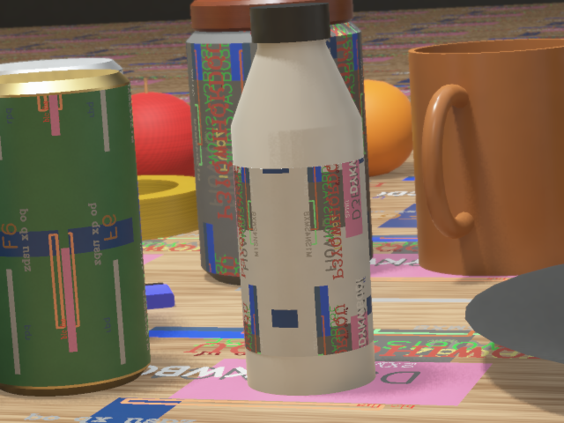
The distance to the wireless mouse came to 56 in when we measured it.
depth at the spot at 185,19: 150 in
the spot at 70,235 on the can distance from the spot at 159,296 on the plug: 6.7 in
